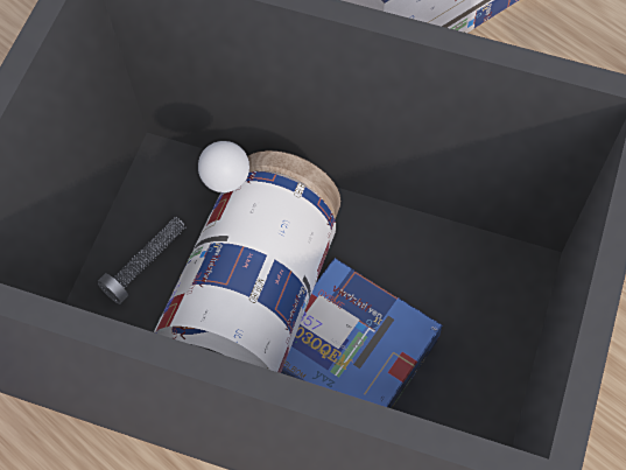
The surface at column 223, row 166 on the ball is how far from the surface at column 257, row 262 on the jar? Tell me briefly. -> roughly 5.6 cm
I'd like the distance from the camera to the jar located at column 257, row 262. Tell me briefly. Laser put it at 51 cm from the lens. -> Depth: 51 cm.
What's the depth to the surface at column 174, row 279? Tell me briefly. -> That's 59.8 cm.
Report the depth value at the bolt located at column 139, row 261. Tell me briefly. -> 59 cm from the camera.
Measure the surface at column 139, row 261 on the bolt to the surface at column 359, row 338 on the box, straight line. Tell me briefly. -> 13.9 cm
